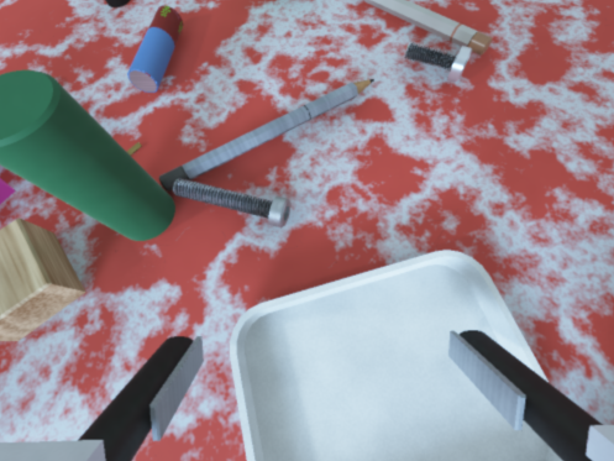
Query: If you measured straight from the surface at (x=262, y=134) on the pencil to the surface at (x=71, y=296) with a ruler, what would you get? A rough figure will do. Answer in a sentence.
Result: Measured in 3D, the distance from the surface at (x=262, y=134) on the pencil to the surface at (x=71, y=296) is 13 centimetres.
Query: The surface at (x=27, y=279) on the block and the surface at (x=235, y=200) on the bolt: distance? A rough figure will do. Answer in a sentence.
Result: From the surface at (x=27, y=279) on the block to the surface at (x=235, y=200) on the bolt it is 10 centimetres.
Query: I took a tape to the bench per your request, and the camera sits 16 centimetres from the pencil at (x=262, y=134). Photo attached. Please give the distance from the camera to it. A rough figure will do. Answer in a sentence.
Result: The range from the camera to the pencil at (x=262, y=134) is 16 centimetres.
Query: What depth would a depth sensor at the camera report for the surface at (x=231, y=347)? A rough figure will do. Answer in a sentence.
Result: Seen from the camera, the surface at (x=231, y=347) lies at a depth of 11 centimetres.
